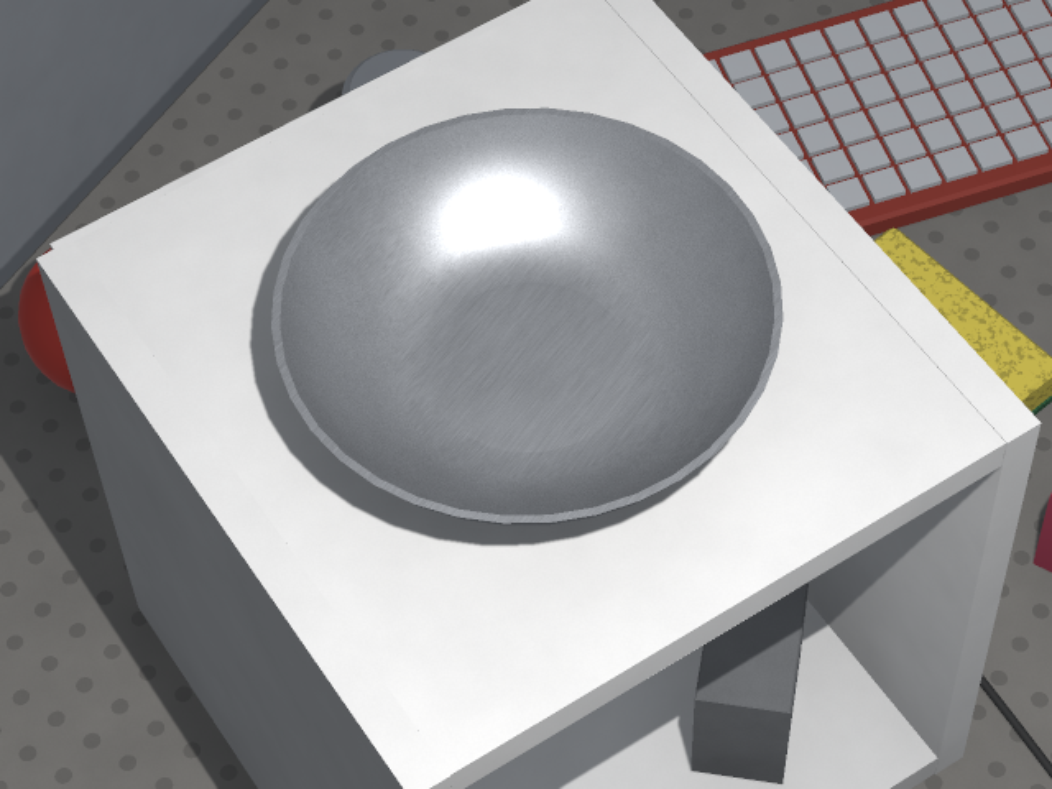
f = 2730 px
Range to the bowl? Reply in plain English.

99.1cm.

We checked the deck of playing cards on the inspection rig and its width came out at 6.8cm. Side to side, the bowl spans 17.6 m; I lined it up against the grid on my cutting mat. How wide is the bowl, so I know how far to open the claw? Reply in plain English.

It looks closer to 17.6cm, so I'd double-check that 17.6 m.

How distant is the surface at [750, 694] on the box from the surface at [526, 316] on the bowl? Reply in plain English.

Around 21.1cm.

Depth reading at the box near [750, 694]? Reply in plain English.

110.9cm.

